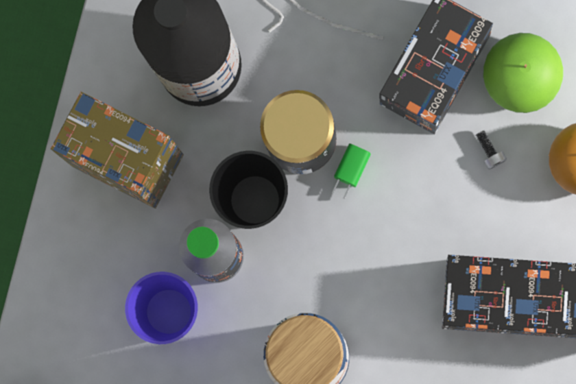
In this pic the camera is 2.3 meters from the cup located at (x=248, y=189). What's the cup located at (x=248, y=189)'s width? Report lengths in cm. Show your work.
Depth ~ 230.0 cm (your figure)
Opposite edges: (209, 189), (287, 189)
Size in pixels = 287 - 209 = 78 px
Focal length ~ 2250 px
Real size = depth * size in pixels / focal length = 230.0 * 78 / 2250 = 8.0 cm
